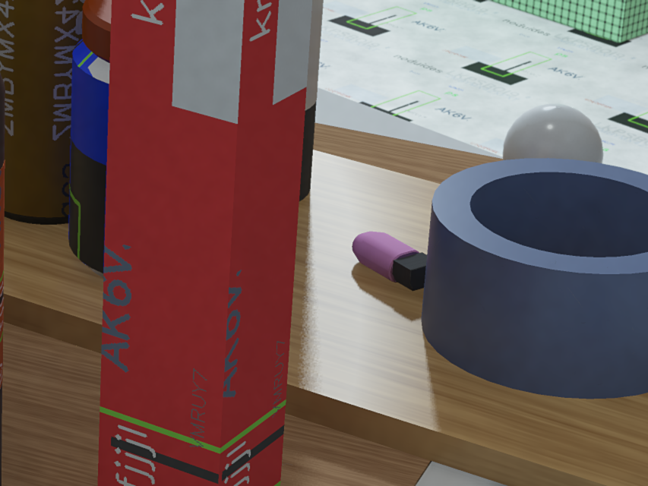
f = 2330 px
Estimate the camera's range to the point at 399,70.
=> 130.5 inches
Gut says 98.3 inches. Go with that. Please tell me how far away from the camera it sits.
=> 130.5 inches
